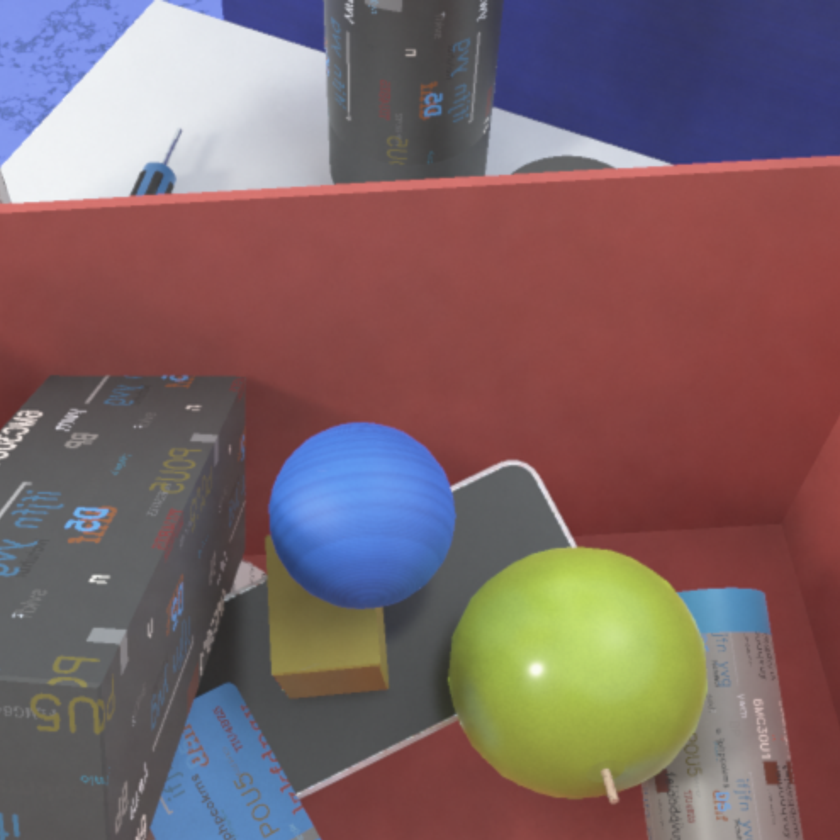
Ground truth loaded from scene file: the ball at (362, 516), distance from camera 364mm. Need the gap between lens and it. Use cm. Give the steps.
Depth ≈ 36.4 cm (from the question)
No estimate is needed, so the answer is 36.4 cm.
